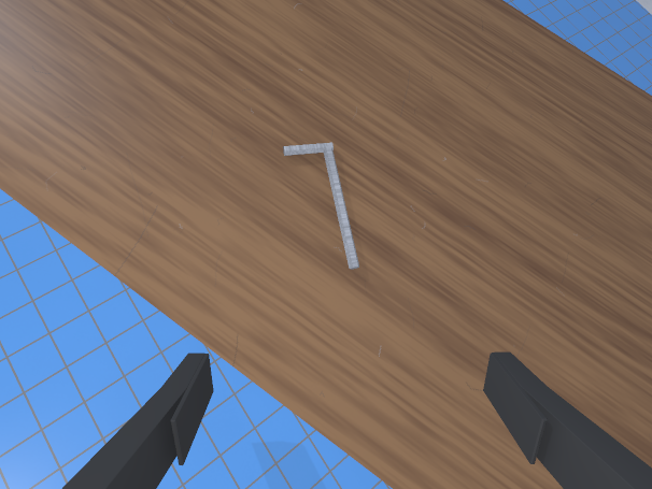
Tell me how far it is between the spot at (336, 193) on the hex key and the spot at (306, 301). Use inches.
around 2.1 inches
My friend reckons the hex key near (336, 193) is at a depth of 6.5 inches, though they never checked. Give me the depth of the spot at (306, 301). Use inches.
around 5.6 inches
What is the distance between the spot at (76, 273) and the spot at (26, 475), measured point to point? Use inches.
around 2.8 inches
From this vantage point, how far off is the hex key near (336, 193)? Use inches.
around 6.1 inches
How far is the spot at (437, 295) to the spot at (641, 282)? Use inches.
around 4.6 inches
